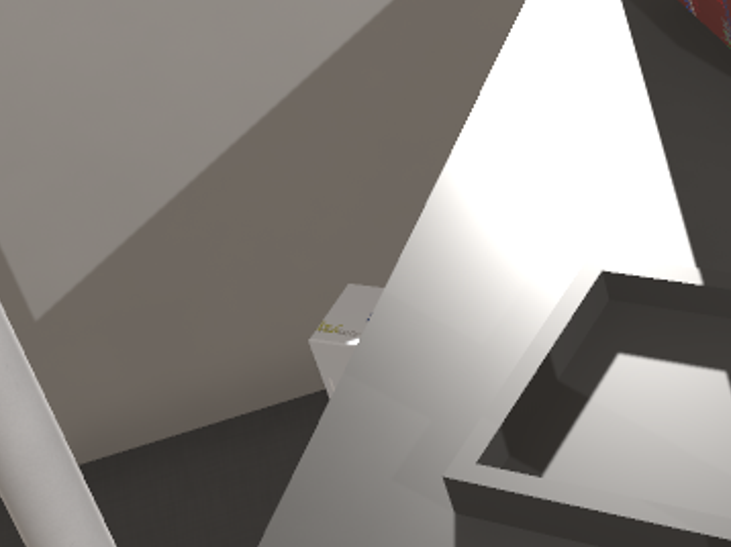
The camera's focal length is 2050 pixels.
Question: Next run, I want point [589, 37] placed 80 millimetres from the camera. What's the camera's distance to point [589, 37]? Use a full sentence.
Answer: The z-distance from the camera to point [589, 37] is 761 millimetres.

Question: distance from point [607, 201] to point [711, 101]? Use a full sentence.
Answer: Point [607, 201] and point [711, 101] are 60 millimetres apart.

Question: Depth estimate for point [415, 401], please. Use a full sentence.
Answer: In camera coordinates, point [415, 401] has a depth of 628 millimetres.

